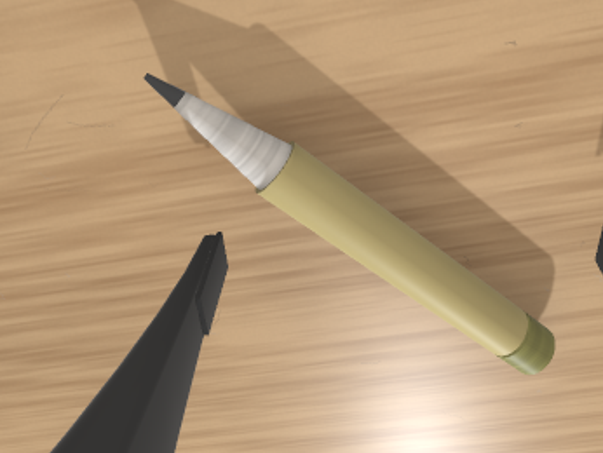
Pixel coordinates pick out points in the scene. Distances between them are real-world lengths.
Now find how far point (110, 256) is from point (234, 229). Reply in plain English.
Estimated: 34 millimeters.

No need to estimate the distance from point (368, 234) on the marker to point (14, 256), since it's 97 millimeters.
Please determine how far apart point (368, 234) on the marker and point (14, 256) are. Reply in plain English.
It's 97 millimeters, as stated.

